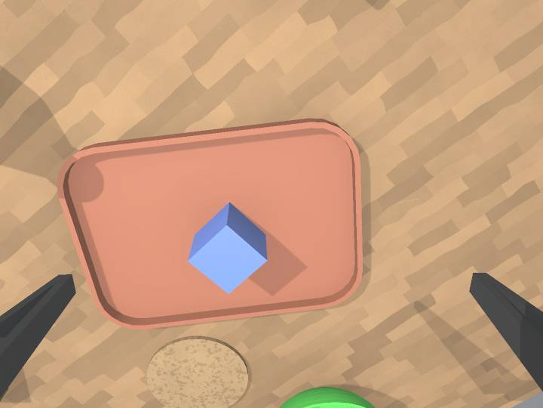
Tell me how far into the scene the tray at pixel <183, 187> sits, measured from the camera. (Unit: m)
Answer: ~0.297 m
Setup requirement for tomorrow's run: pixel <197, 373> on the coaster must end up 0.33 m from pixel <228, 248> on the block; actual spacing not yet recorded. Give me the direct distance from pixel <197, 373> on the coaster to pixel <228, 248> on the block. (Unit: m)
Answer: ~0.155 m
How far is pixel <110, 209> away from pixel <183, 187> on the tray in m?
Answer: ~0.057 m
